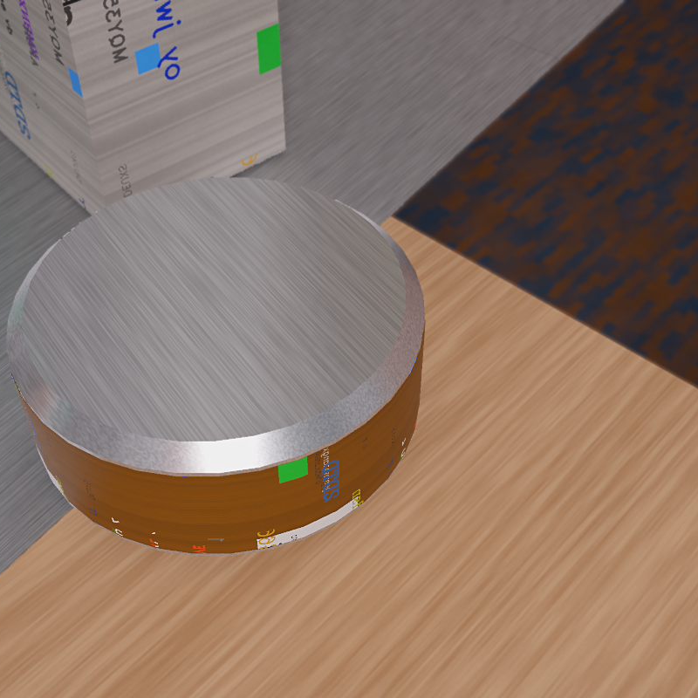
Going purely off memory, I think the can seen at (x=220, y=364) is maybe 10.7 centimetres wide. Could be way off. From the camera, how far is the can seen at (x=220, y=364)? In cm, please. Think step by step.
Real size ≈ 8.0 cm
Edges: (10, 366), (421, 366)
Size in the image = 421 − 10 = 411 px
Focal length ≈ 1050 px
Distance from the camera = focal length × real size ÷ size in the image = 1050 × 8.0 ÷ 411 = 20.4 cm
